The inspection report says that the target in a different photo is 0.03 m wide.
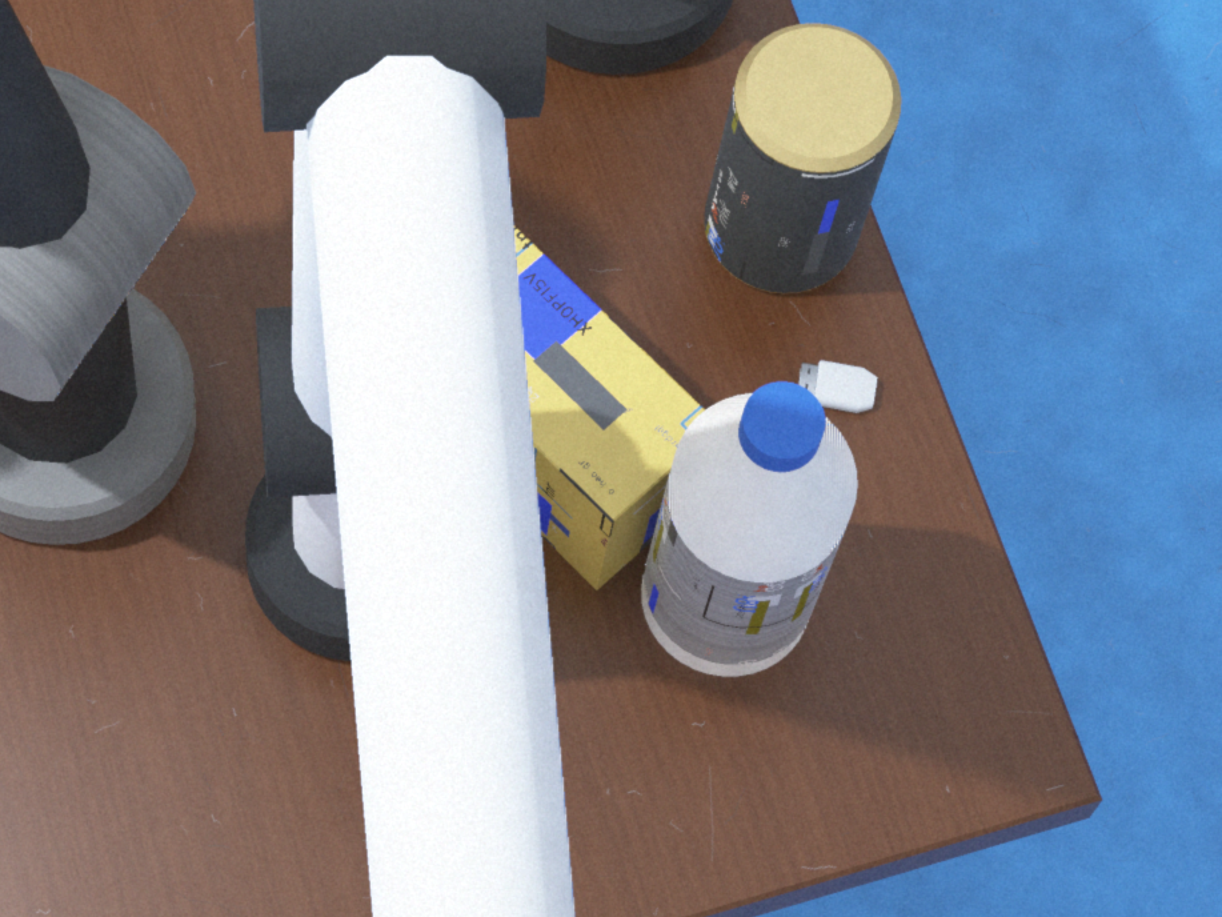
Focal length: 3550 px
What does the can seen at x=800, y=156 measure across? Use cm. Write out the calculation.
Distance from the camera: about 141.2 cm
Endpoints: (721, 138), (878, 178)
Size in the image = sqrt((878 - 721)^2 + (178 - 138)^2) = 162 px
Real size = distance from the camera * size in the image / focal length = 141.2 * 162 / 3550 = 6.4 cm
